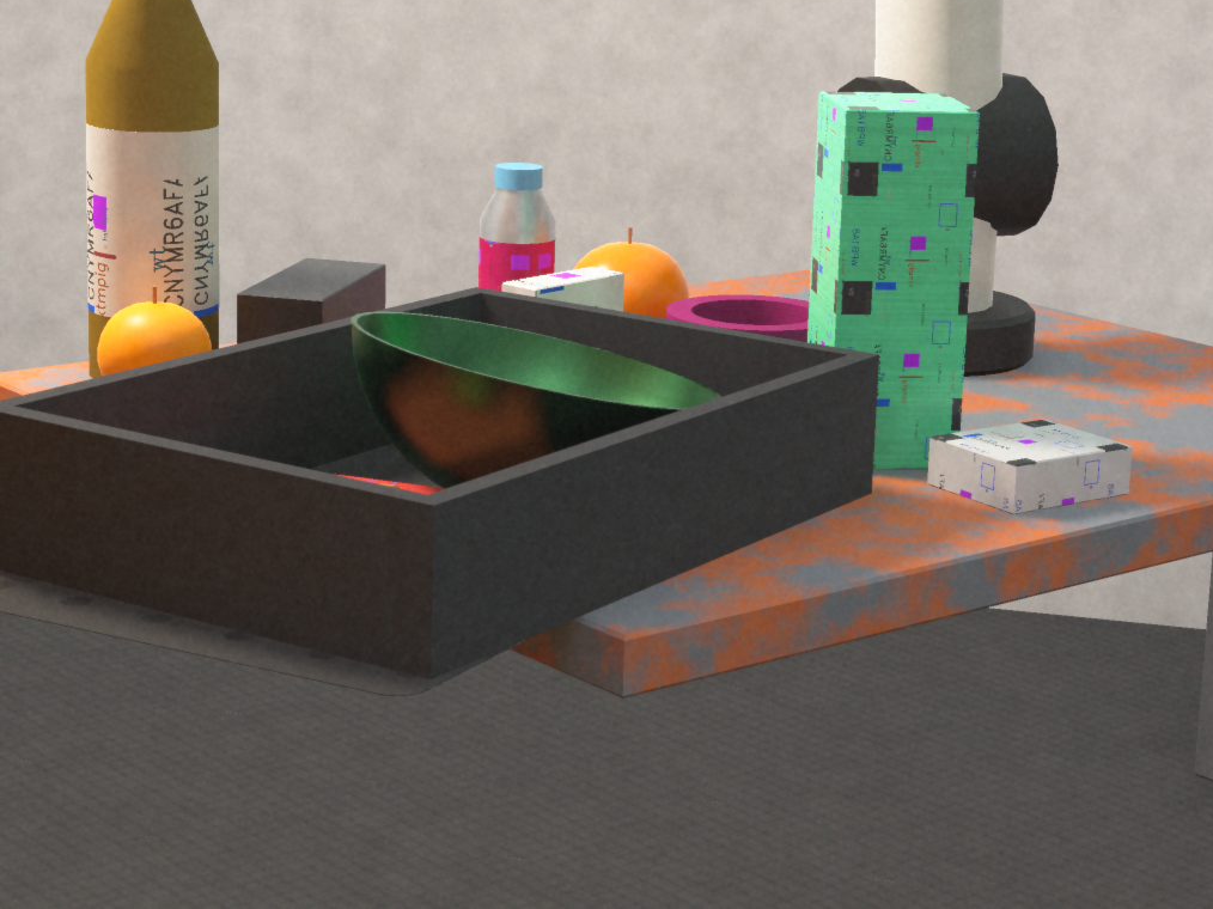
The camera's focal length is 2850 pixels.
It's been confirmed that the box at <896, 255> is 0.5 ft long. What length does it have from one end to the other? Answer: 0.5 ft
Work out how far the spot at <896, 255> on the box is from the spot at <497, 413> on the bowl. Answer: 0.7 ft
